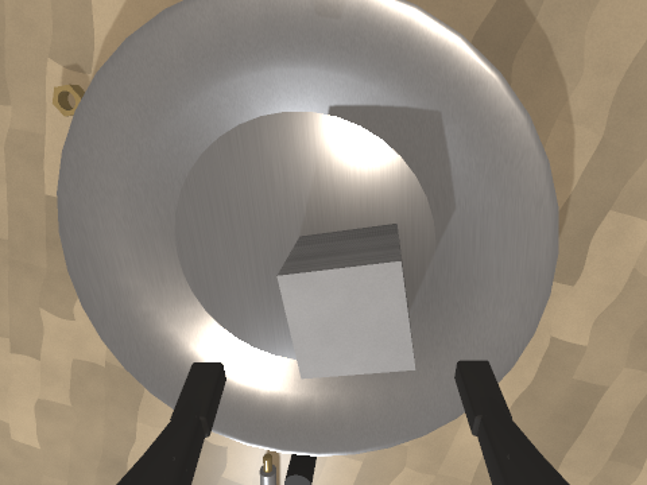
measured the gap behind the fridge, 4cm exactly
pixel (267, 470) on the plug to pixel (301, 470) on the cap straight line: 3.4cm
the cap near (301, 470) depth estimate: 23cm
